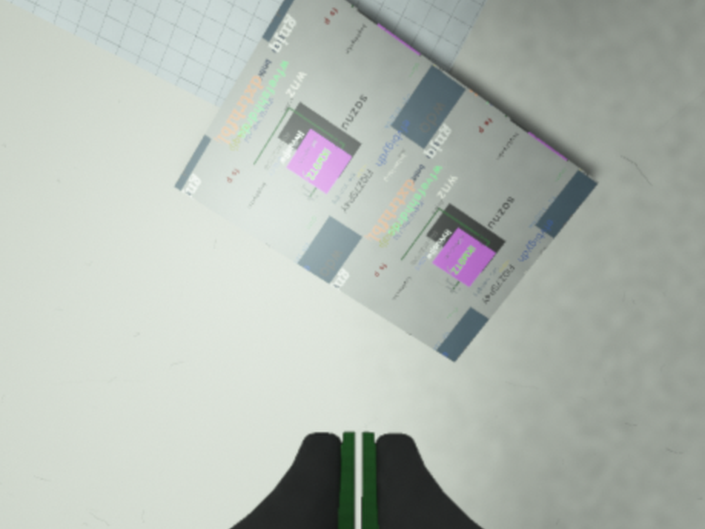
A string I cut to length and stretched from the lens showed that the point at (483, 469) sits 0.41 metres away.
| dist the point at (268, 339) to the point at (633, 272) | 0.21 metres. |
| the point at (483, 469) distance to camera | 0.41 metres. |
